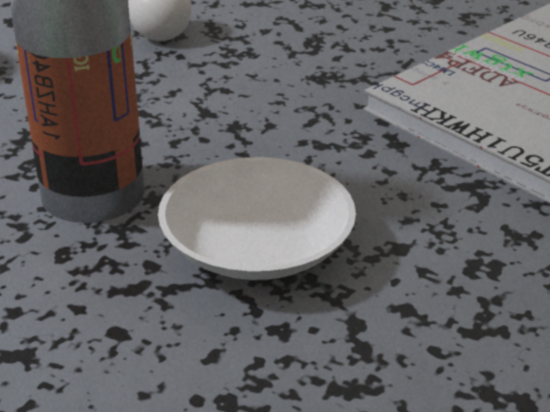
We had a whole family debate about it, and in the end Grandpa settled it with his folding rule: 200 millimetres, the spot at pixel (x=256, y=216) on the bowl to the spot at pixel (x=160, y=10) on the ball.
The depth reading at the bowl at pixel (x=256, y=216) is 481 millimetres.
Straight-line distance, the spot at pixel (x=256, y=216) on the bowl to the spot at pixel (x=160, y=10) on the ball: 200 millimetres.
